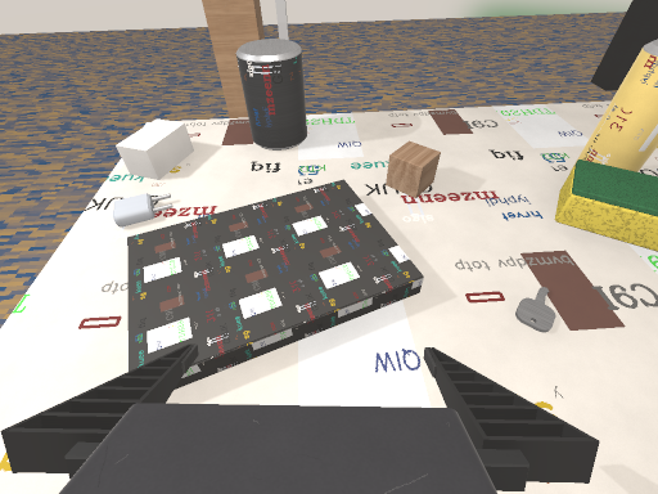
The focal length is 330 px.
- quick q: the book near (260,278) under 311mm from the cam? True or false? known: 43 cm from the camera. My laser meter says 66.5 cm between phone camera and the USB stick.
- false
